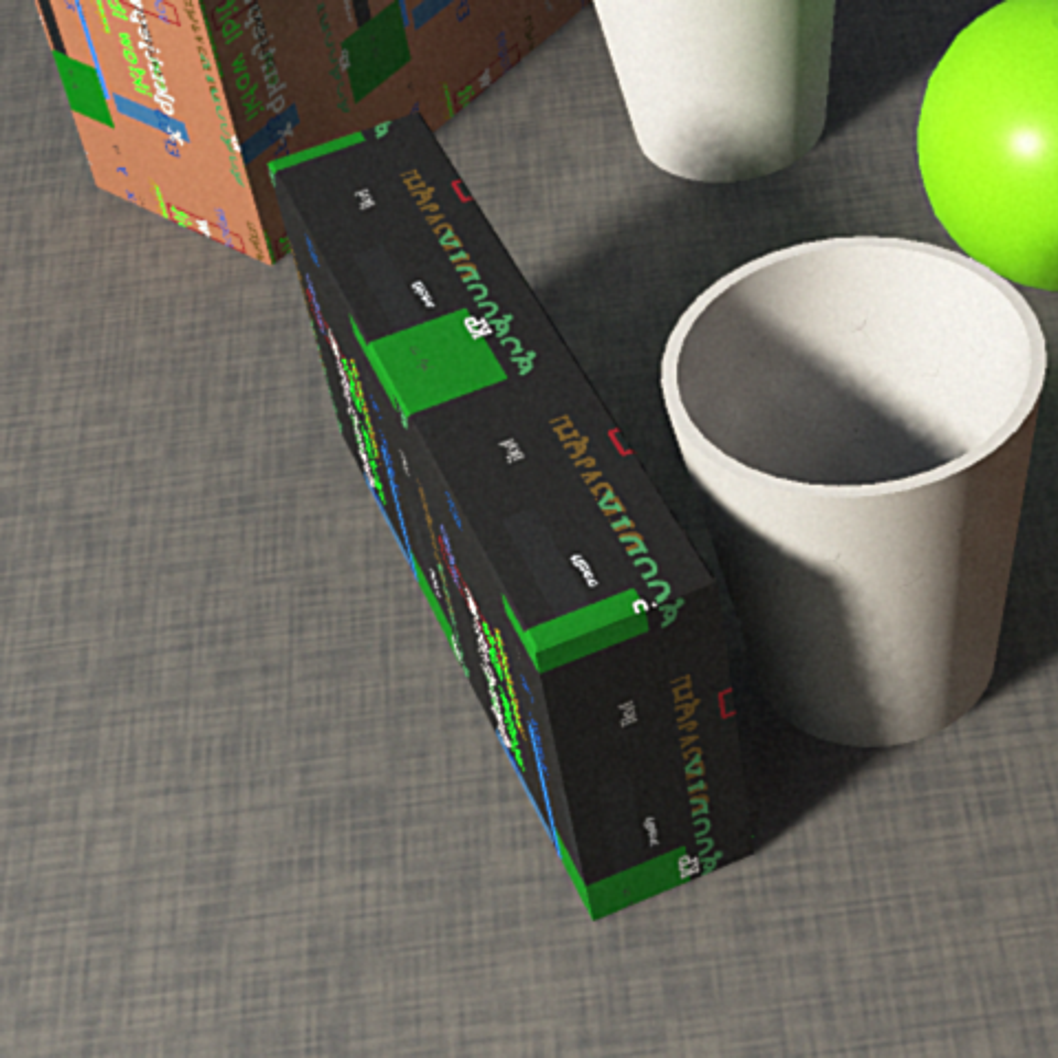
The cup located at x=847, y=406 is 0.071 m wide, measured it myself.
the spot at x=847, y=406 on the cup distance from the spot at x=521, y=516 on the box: 0.1 m
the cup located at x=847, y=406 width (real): 0.071 m
